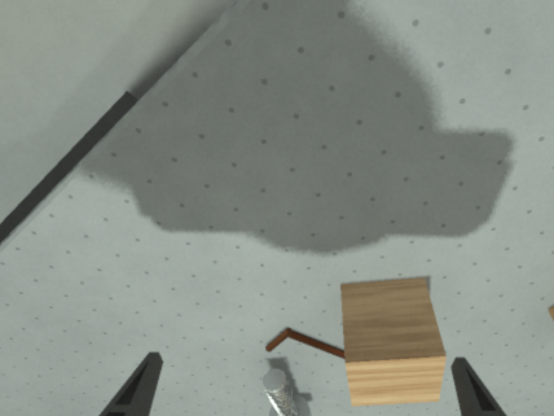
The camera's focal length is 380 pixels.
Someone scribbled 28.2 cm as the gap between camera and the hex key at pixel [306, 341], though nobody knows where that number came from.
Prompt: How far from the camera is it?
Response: About 23.5 cm from the camera.

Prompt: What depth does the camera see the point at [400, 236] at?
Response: That's 17.9 cm.

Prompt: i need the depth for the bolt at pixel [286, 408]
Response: It's about 25.7 cm away.

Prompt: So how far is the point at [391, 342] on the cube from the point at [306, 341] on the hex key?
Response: 7.4 cm

